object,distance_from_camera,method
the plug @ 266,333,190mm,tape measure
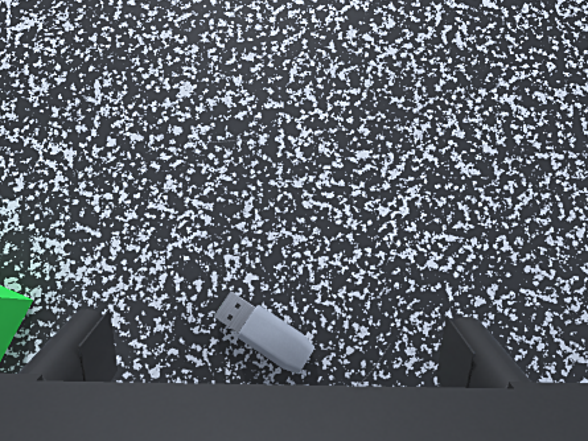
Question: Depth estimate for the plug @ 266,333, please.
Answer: According to the information above, 190mm.

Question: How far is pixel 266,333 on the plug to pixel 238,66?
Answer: It comes to 146mm.

